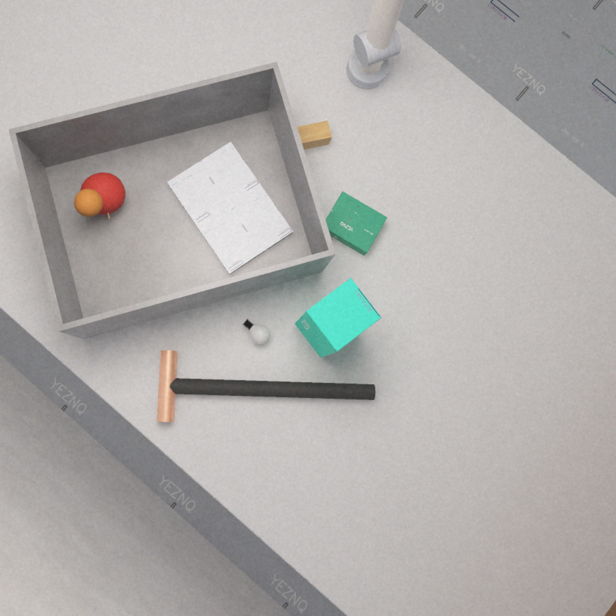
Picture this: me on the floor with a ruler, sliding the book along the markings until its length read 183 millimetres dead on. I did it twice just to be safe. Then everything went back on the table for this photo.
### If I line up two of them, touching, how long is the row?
366 millimetres

